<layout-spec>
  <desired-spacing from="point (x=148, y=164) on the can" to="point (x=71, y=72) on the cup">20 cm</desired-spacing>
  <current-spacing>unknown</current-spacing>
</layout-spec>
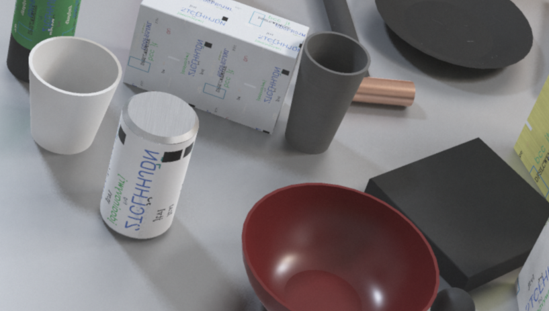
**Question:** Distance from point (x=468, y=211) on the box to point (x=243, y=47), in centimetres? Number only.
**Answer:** 26.6

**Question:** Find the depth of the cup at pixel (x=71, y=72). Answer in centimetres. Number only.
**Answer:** 130.4

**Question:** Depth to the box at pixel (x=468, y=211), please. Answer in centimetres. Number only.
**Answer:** 133.3

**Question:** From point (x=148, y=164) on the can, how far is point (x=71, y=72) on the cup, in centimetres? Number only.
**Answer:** 18.1

